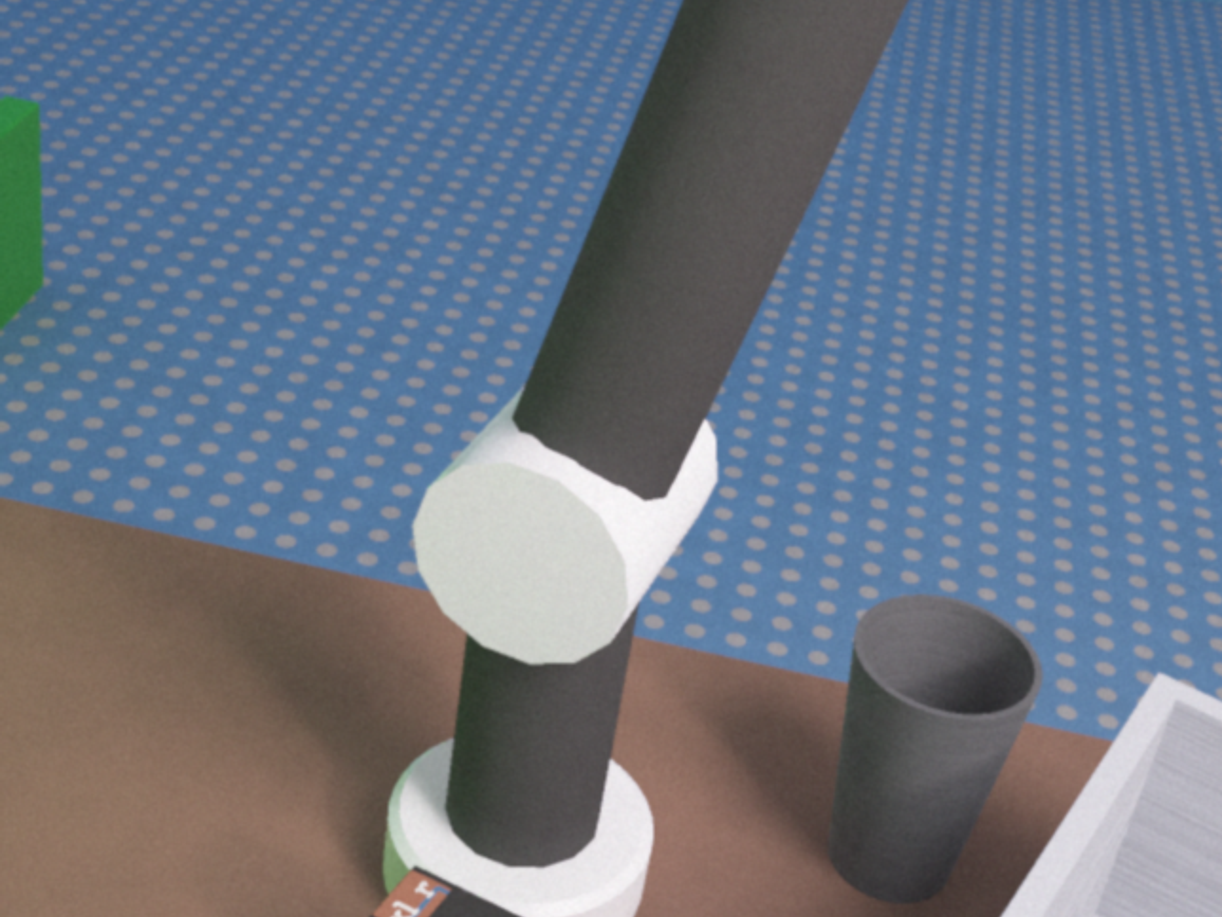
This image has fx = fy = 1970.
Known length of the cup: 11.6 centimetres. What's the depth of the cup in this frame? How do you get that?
Real size: about 11.6 cm (as stated)
Edges: (917, 900), (955, 598)
Apparent size = sqrt((955 - 917)^2 + (900 - 598)^2) = 304 px
Depth = focal length * real size / apparent size = 1970 * 11.6 / 304 = 75.2 cm
